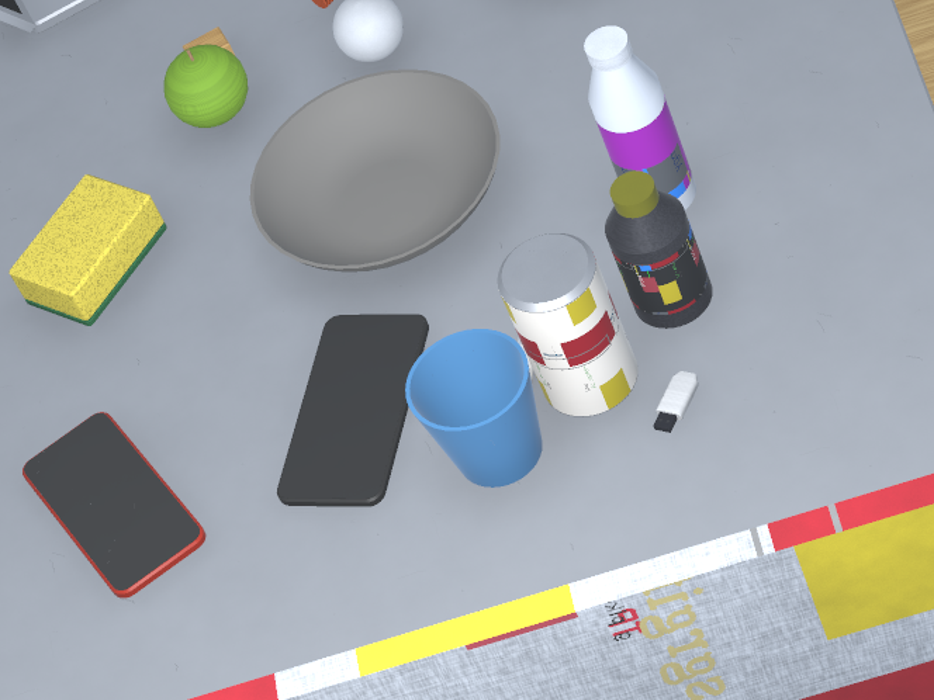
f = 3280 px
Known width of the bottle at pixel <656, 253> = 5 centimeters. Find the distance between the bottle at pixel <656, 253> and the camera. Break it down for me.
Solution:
True size = 5.0 cm, as given
Endpoints: (616, 263), (692, 234)
Size in pixels = √((692 − 616)² + (263 − 234)²) = 81 px
Distance from the camera = focal length × true size ÷ size in pixels = 3280 × 5.0 ÷ 81 = 202.5 cm
